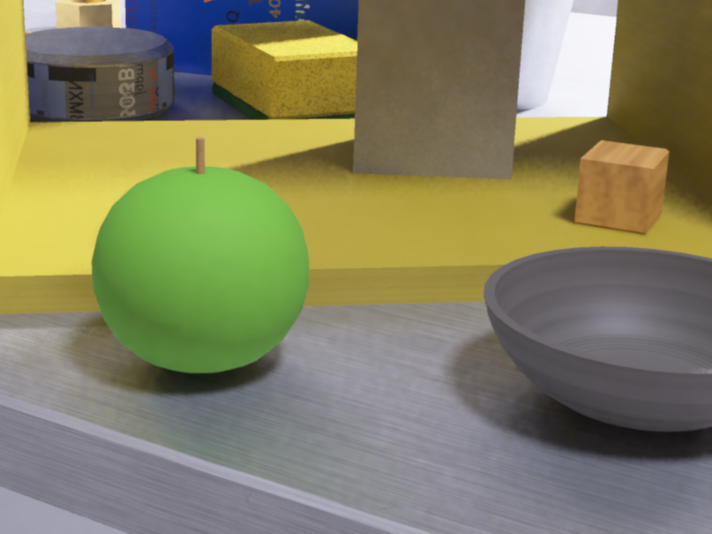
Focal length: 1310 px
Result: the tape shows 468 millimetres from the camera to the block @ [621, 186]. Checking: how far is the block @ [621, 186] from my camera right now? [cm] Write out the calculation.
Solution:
Distance from the camera = 46.8 cm, as given
Answer: 46.8 cm
